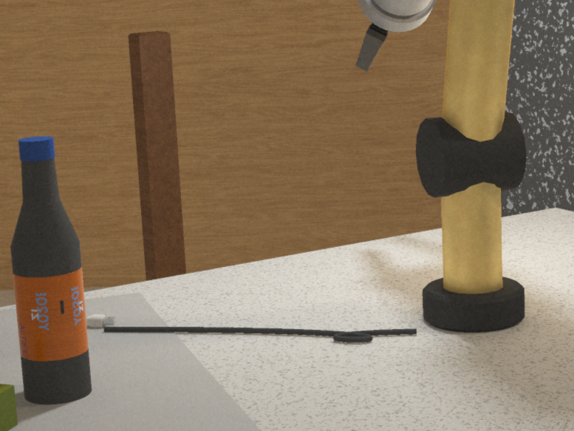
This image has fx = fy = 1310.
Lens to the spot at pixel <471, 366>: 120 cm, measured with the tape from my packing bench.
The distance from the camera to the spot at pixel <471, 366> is 120 cm.
